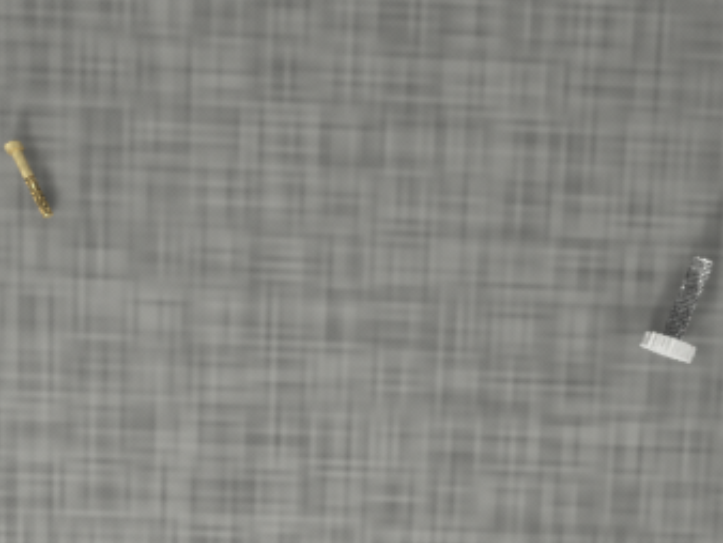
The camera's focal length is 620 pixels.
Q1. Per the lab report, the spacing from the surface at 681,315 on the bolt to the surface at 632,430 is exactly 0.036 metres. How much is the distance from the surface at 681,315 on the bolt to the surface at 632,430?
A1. I get 0.036 metres.

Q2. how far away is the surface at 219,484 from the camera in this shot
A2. That's 0.176 metres.

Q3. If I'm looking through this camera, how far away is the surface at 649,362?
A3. Depth: 0.175 metres.

